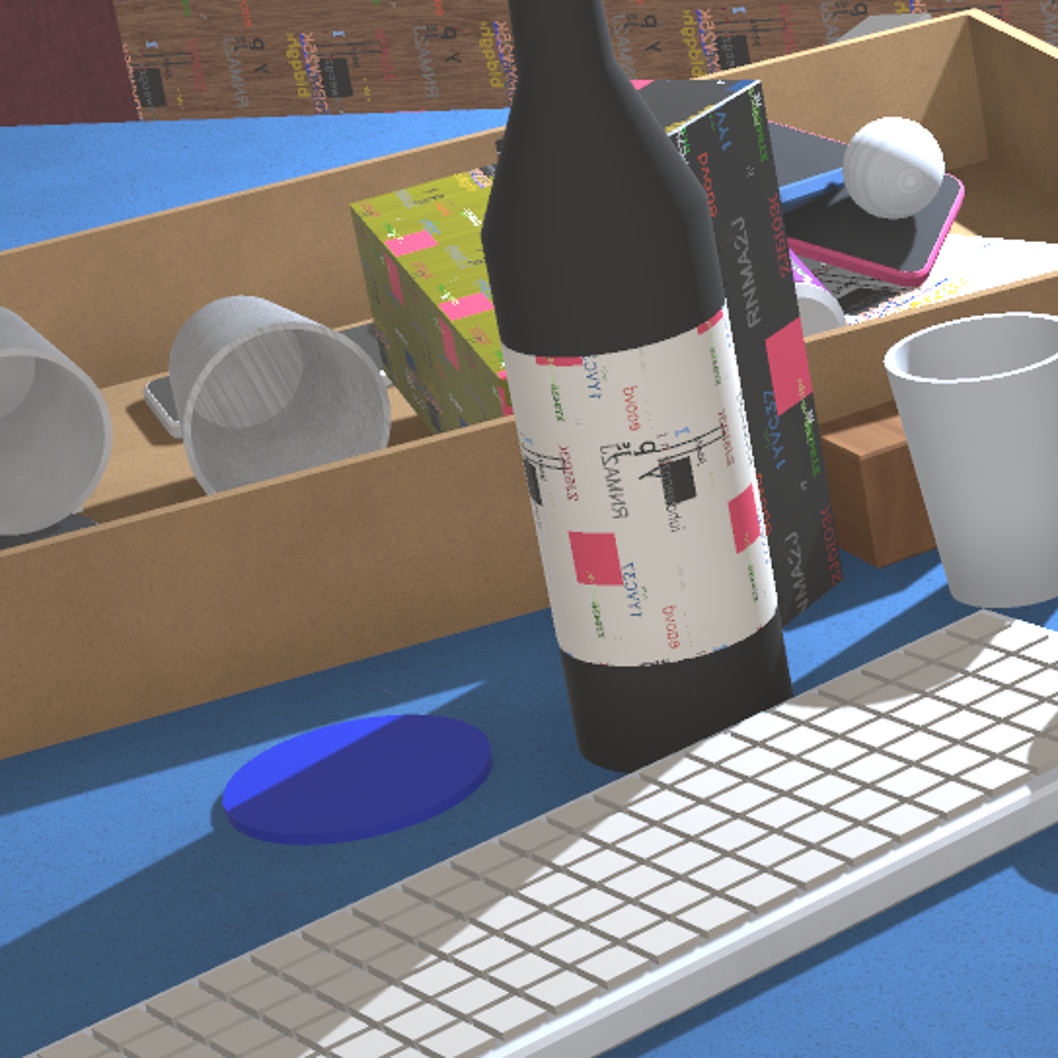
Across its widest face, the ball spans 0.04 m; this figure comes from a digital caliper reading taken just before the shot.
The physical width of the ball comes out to 0.04 m.
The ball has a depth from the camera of 1.71 m.
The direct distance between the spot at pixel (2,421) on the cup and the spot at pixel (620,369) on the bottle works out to 0.41 m.
